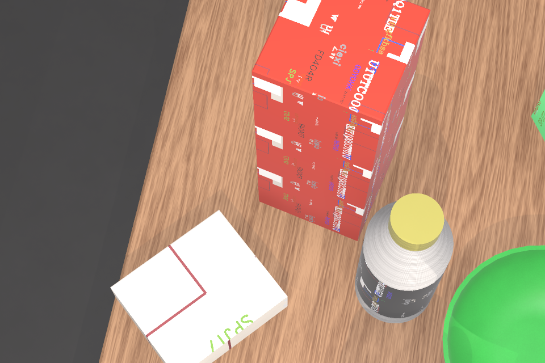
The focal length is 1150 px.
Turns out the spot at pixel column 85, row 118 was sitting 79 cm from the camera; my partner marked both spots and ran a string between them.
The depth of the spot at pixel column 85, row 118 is 79 cm.
